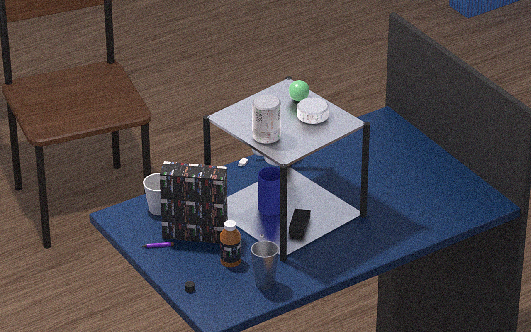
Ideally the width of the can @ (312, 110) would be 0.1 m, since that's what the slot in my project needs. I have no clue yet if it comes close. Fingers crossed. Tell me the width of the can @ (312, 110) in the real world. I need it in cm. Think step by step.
Depth ≈ 489.7 cm
Edges: (297, 110), (328, 110)
Size in the image = 328 − 297 = 31 px
Focal length ≈ 1850 px
Real size = depth × size in the image ÷ focal length = 489.7 × 31 ÷ 1850 = 8.2 cm
